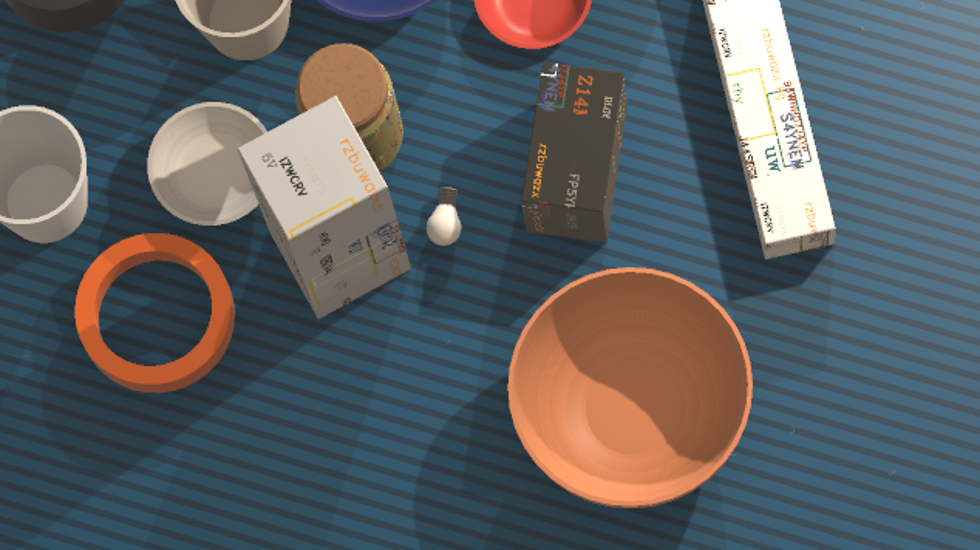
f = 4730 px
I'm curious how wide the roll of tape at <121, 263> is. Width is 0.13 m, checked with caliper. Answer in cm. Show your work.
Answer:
True span = 13.0 cm (your figure)
So the width is 13.0 cm.
